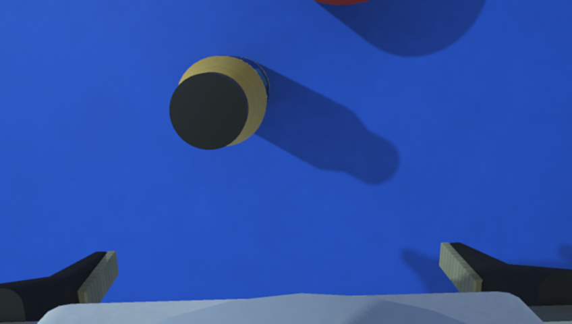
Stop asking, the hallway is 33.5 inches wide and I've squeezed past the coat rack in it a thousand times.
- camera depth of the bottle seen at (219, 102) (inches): 6.9
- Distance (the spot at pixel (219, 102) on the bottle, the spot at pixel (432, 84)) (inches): 7.3
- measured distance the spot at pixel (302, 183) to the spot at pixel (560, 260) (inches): 8.1
